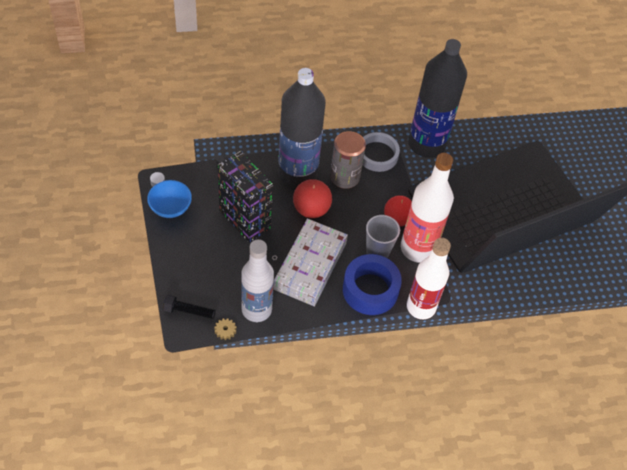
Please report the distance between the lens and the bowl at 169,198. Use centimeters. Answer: ~194cm
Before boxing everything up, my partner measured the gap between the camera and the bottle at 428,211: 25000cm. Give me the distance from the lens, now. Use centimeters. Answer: It looks closer to 175cm, so I'd double-check that 25000cm.
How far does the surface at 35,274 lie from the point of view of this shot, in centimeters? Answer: ~264cm
